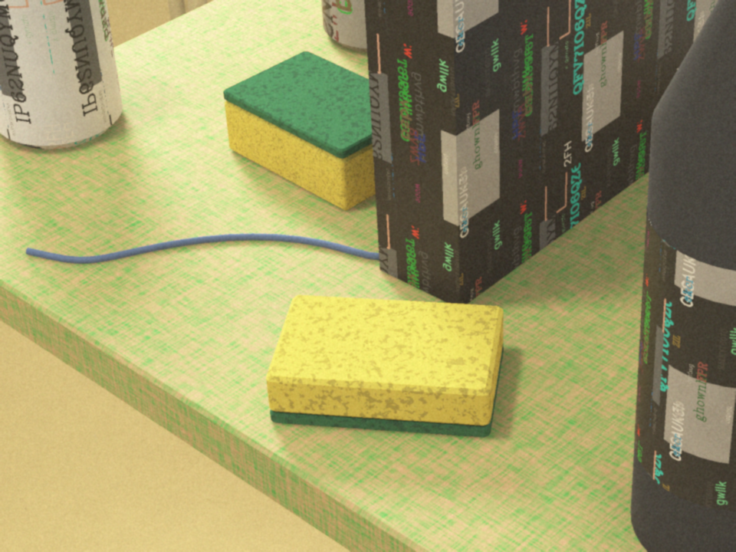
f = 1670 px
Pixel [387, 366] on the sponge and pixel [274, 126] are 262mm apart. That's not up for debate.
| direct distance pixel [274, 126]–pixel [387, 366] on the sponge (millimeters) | 262 |
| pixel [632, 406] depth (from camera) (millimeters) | 916 |
